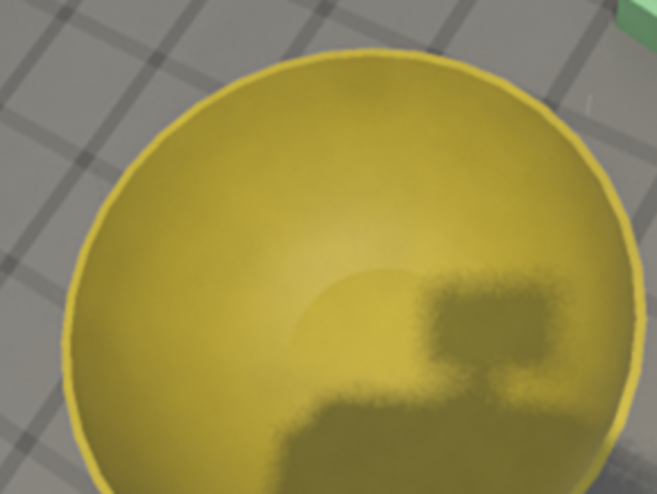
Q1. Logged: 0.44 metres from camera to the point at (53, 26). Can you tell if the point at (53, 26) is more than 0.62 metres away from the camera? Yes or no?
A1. no

